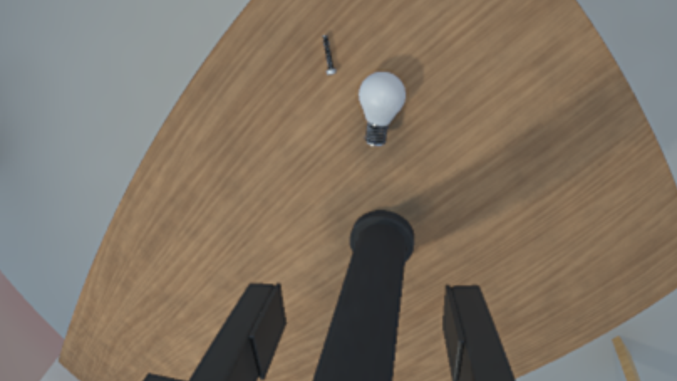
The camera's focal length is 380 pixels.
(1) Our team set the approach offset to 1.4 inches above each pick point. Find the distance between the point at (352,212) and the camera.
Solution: 20.4 inches.
